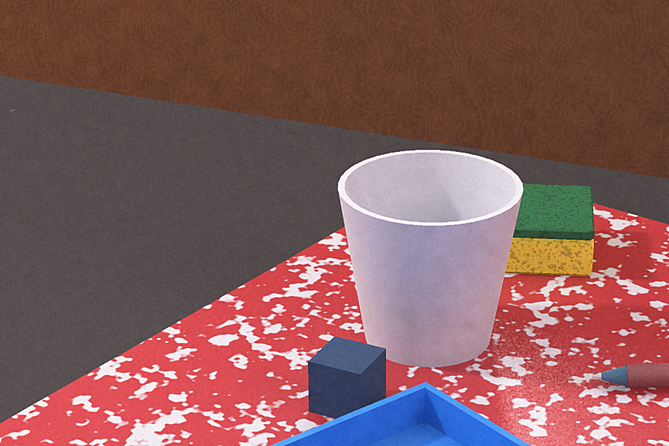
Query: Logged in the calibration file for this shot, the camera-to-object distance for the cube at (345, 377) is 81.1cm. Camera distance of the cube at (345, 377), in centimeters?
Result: 81.1 cm.
